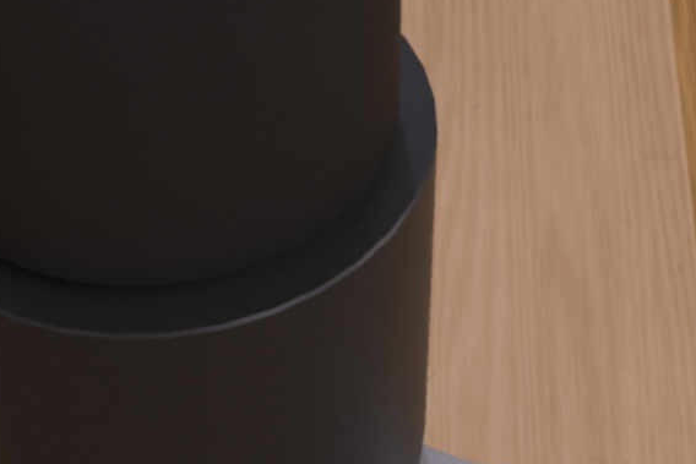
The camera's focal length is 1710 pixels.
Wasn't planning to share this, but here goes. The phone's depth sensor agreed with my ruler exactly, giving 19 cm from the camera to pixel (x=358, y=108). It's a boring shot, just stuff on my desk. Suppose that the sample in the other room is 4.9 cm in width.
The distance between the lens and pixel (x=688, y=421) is 50 cm.
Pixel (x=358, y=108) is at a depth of 19 cm.
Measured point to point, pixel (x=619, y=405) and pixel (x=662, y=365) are 2 cm apart.
